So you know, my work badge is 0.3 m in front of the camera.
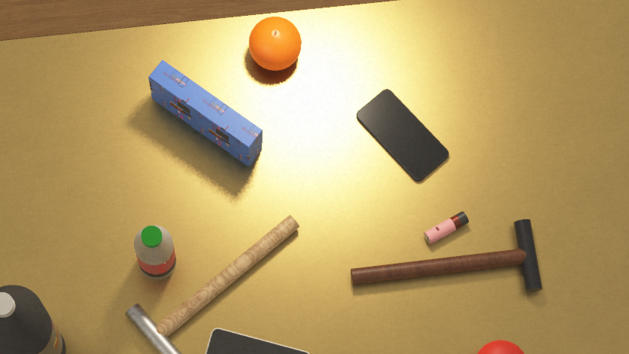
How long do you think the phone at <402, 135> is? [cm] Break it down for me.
Depth ≈ 223.4 cm
Edges: (370, 100), (434, 168)
Apparent size = √((434 - 370)² + (168 - 100)²) = 93 px
Focal length ≈ 1420 px
Real size = depth × apparent size / focal length = 223.4 × 93 / 1420 = 14.6 cm
